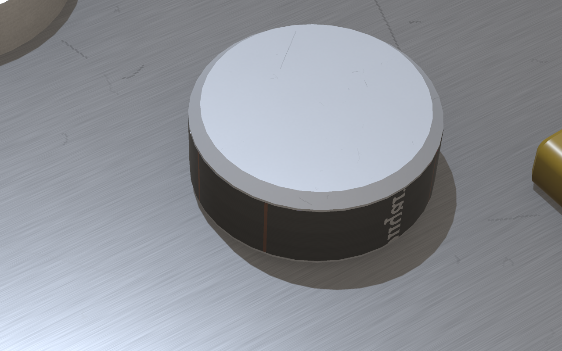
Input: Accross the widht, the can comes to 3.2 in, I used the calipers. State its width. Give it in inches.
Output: 3.2
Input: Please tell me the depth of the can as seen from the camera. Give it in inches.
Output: 17.4
